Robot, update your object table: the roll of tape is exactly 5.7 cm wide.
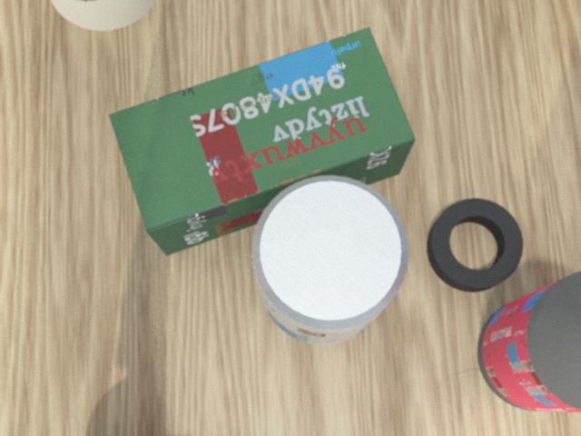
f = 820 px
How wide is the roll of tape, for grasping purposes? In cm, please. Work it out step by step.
True size = 5.7 cm (as stated)
There's nothing to calculate: the width is 5.7 cm.
